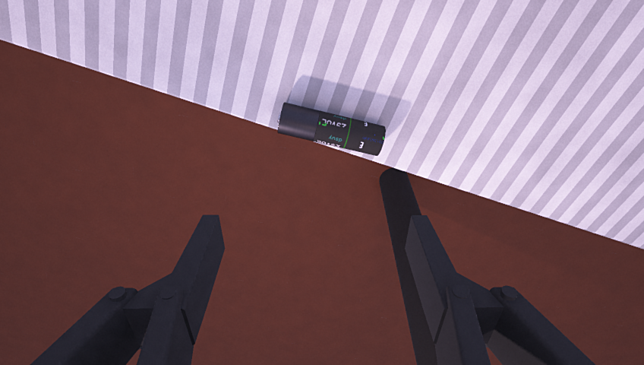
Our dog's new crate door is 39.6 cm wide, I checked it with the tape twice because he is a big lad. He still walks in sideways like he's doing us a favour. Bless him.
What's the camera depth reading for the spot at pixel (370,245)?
123.1 cm
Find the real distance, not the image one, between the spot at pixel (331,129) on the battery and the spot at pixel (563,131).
16.3 cm
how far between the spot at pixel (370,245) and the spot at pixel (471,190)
98.4 cm
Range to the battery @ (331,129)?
22.8 cm
